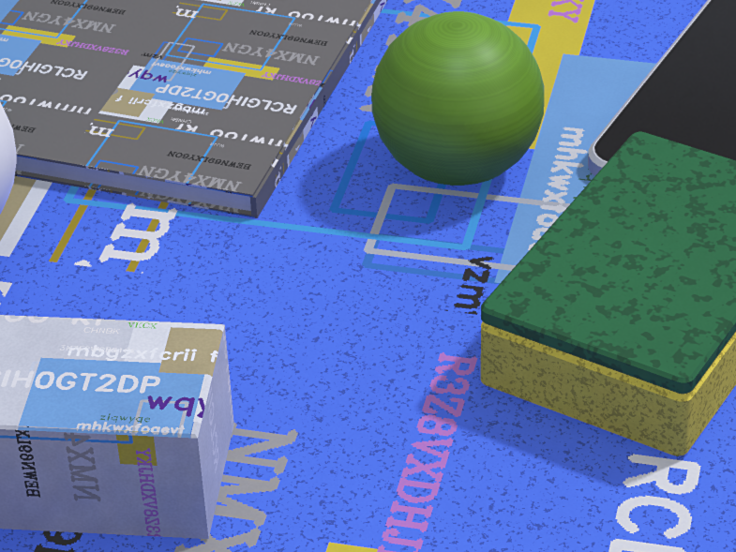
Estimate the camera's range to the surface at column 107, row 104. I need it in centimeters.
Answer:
Somewhere near 75.9 cm.
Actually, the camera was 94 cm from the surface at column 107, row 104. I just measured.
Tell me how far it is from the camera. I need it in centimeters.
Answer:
That's 94 cm.
